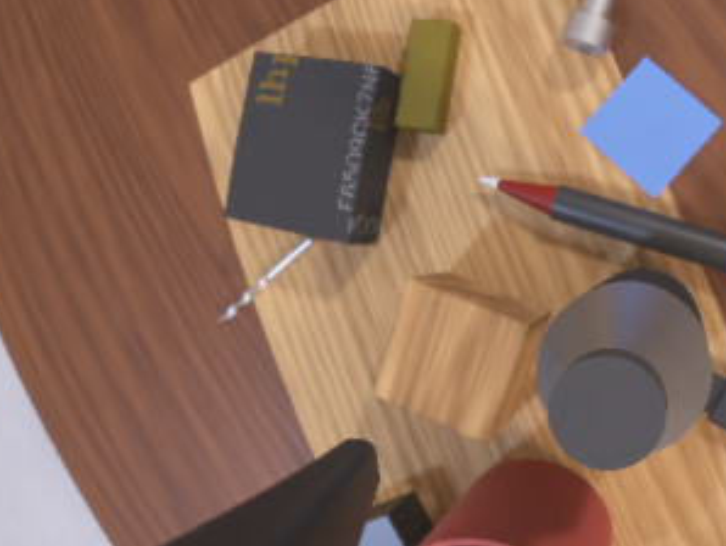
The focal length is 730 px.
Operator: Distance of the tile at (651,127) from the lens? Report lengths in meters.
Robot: 0.325
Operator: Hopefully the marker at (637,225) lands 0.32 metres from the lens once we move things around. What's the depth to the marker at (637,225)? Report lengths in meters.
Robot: 0.317
